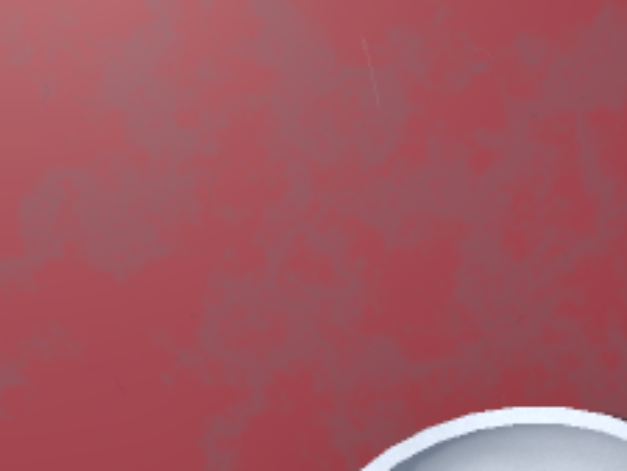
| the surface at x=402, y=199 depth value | 152 millimeters |
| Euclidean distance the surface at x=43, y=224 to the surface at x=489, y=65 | 85 millimeters |
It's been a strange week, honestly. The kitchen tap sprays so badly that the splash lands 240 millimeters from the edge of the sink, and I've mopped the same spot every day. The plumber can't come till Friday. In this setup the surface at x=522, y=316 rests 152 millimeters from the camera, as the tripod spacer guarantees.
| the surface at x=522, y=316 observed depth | 152 millimeters |
